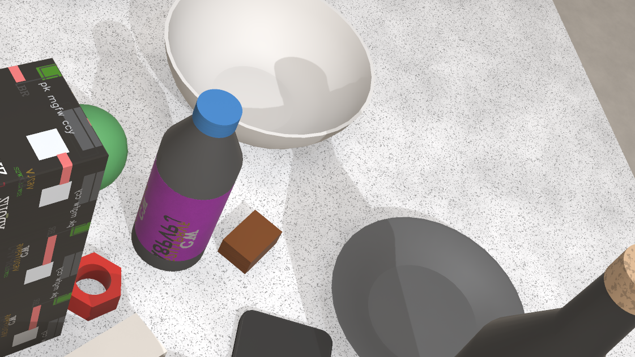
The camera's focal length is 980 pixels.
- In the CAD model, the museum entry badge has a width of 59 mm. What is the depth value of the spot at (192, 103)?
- Approximately 768 mm.
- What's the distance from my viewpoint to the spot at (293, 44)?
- Approximately 884 mm.
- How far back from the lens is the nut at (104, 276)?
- Approximately 694 mm.
